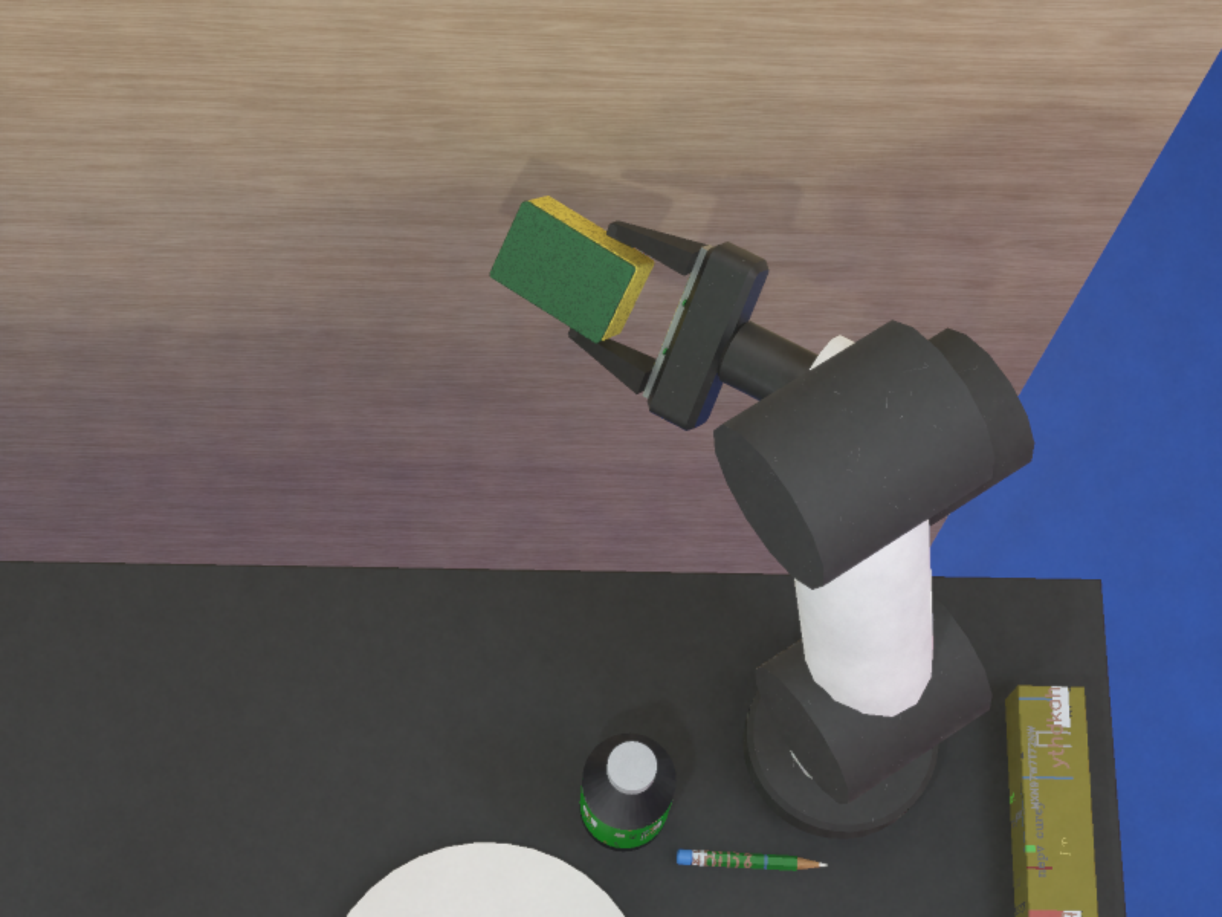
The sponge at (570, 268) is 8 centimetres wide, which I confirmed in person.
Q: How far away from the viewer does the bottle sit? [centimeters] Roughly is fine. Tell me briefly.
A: 163 centimetres.
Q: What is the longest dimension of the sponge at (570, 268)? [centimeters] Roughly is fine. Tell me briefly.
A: 12 centimetres.
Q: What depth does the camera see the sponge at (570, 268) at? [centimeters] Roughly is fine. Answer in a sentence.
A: It's 168 centimetres away.
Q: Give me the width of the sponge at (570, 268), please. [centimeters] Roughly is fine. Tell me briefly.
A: 8 centimetres
